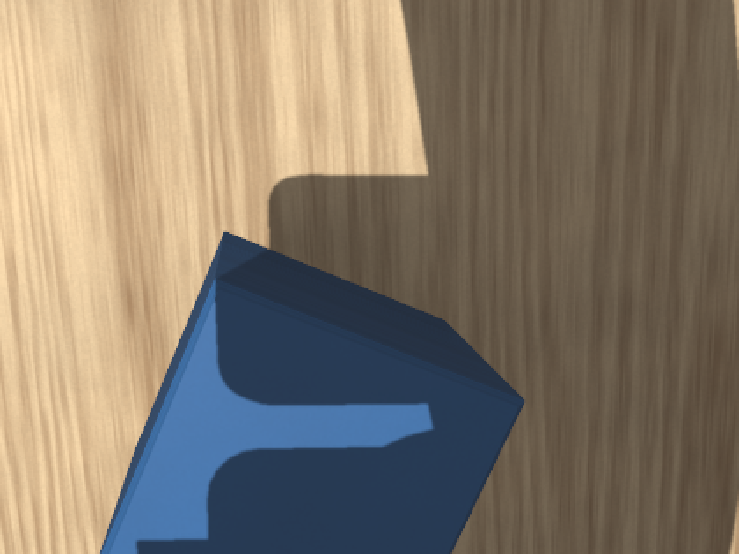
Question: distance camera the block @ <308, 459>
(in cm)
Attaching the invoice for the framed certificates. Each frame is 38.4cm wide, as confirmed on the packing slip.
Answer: Approximately 13.9cm.

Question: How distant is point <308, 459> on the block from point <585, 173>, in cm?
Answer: Approximately 10.9cm.

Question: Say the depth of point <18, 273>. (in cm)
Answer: Approximately 18.4cm.

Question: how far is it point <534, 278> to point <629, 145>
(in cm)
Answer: Approximately 4.2cm.

